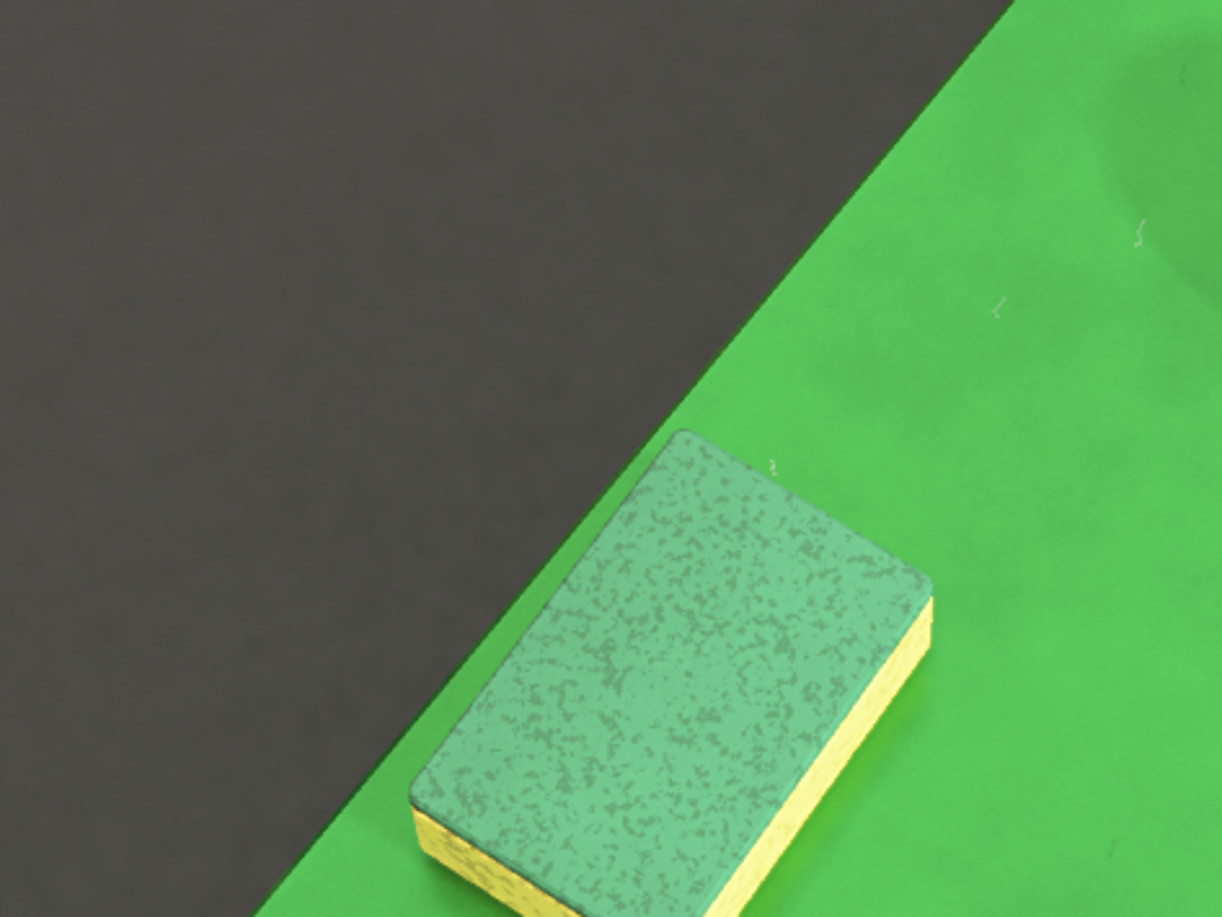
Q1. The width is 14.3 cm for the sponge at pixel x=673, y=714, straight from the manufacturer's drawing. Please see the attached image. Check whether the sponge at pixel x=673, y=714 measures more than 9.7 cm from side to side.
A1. Yes.

